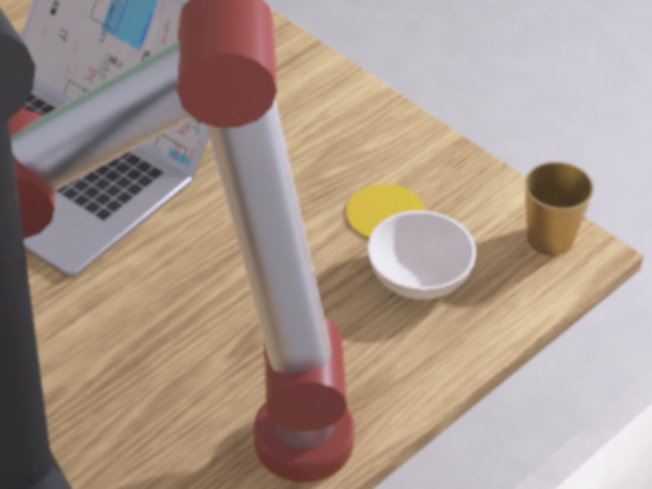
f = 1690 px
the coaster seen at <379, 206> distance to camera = 84 inches.
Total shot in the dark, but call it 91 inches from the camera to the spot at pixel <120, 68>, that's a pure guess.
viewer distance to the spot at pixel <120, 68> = 86 inches.
